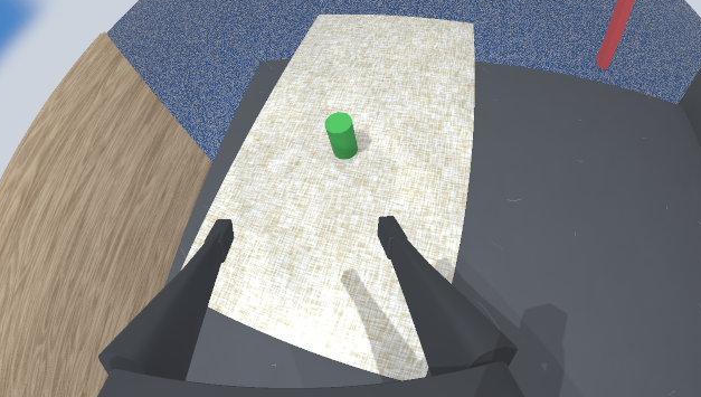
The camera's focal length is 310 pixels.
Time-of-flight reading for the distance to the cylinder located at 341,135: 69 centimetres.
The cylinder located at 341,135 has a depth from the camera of 69 centimetres.
